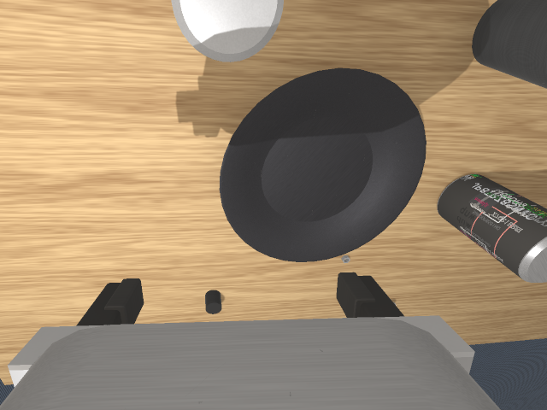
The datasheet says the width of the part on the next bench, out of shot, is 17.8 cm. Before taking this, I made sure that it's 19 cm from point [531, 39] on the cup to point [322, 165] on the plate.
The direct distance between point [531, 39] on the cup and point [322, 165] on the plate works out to 19 cm.
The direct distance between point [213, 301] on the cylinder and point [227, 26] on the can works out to 34.2 cm.
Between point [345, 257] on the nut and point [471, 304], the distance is 28.6 cm.
